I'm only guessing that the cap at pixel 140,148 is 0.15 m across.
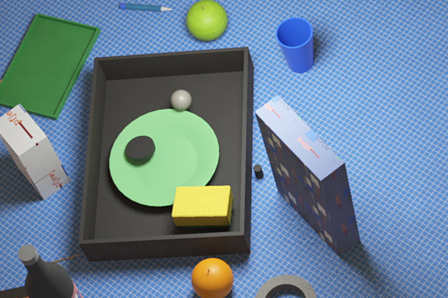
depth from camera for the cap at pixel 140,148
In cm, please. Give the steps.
Actual size ~ 5.5 cm
Edge pixels: (127, 155), (153, 142)
Size in pixels = sqrt((153 - 127)**2 + (155 - 142)**2) = 29 px
Focal length ~ 1430 px
Depth = focal length * actual size / size in pixels = 1430 * 5.5 / 29 = 271.2 cm
